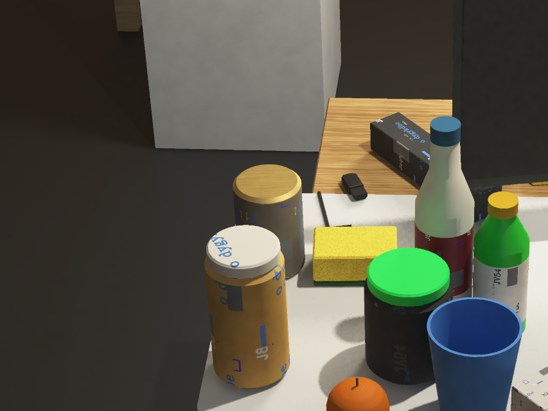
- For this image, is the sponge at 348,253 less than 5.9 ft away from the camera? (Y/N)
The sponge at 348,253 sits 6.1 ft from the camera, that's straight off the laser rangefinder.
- N.
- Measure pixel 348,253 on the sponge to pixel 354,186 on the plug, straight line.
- 0.6 ft
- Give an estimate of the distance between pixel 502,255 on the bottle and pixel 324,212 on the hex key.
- It comes to 1.1 ft.
